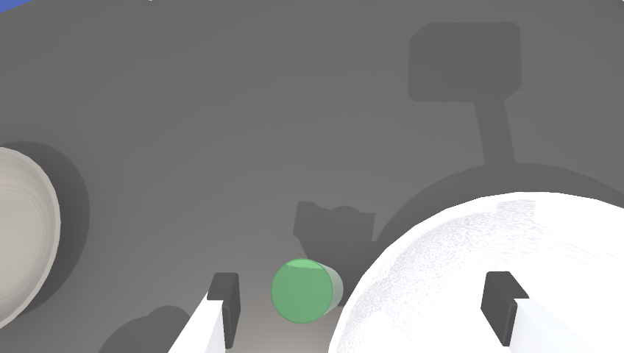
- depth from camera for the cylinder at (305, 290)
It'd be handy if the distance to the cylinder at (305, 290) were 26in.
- 6.4in.
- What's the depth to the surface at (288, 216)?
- 9.5in.
